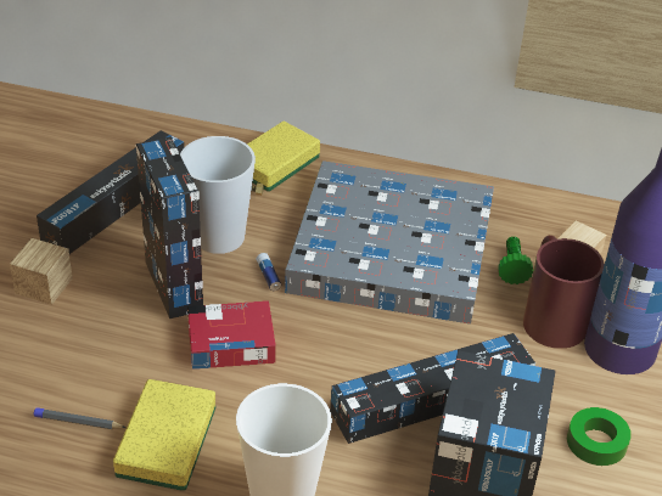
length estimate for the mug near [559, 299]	0.12 m
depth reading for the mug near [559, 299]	1.28 m
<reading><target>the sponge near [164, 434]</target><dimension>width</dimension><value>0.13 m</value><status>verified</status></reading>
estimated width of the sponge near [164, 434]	0.13 m
